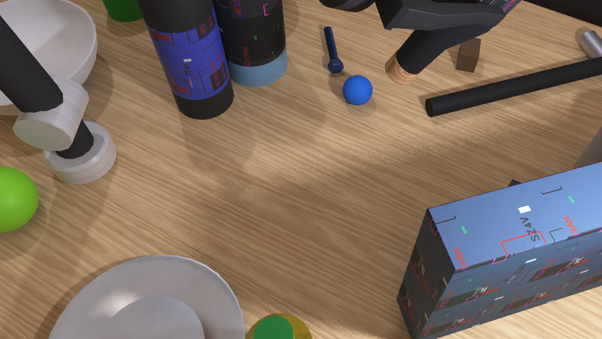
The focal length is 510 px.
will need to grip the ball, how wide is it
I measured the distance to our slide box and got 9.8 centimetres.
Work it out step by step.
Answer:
Distance: about 65.9 cm
Edge pixels: (342, 90), (372, 90)
Size in pixels = 372 - 342 = 30 px
Actual size = distance * size in pixels / focal length = 65.9 * 30 / 510 = 3.9 cm
